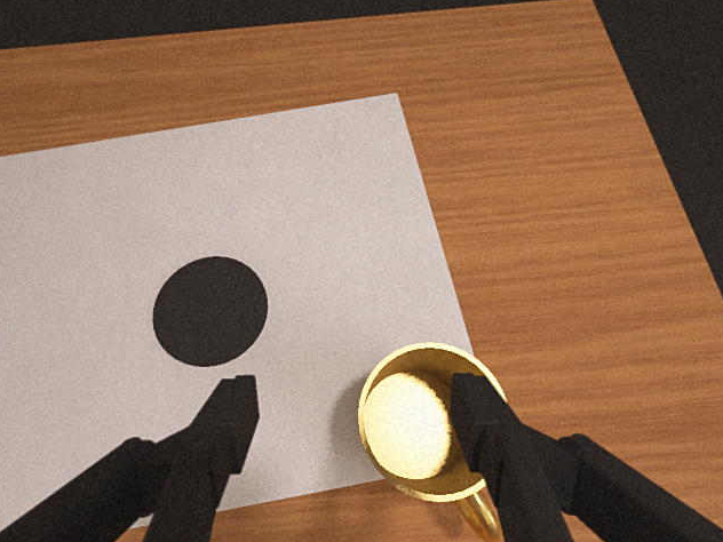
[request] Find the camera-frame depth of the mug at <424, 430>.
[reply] 31.2 centimeters
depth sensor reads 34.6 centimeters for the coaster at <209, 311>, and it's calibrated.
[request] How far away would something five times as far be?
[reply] 173 centimeters
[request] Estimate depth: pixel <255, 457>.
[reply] 30.6 centimeters
